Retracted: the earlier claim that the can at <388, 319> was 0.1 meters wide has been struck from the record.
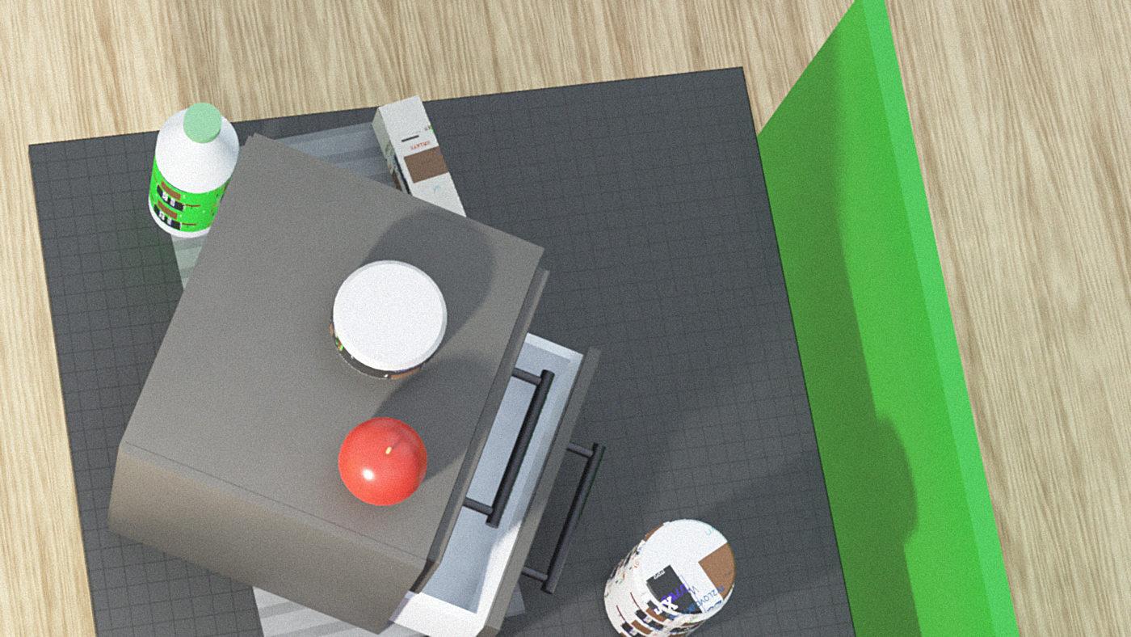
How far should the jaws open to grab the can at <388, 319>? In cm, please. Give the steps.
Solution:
Distance ≈ 230.4 cm
Opposite edges: (335, 300), (441, 340)
Size in pixels = sqrt((441 - 335)^2 + (340 - 300)^2) = 113 px
Focal length ≈ 3100 px
Real size = distance * size in pixels / focal length = 230.4 * 113 / 3100 = 8.4 cm
